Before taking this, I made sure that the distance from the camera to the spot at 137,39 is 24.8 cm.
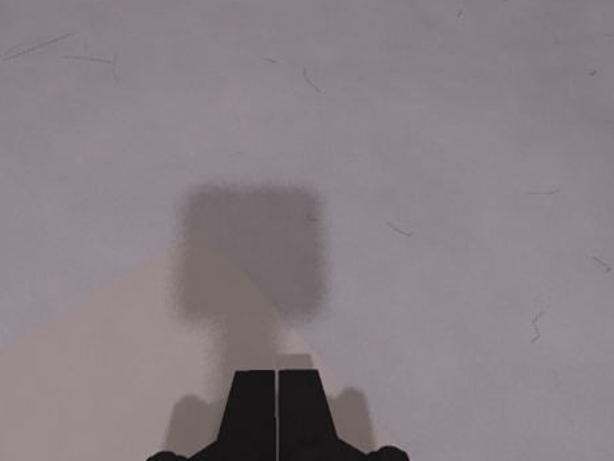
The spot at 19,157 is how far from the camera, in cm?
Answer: 20.7
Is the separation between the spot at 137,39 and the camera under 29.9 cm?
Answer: yes
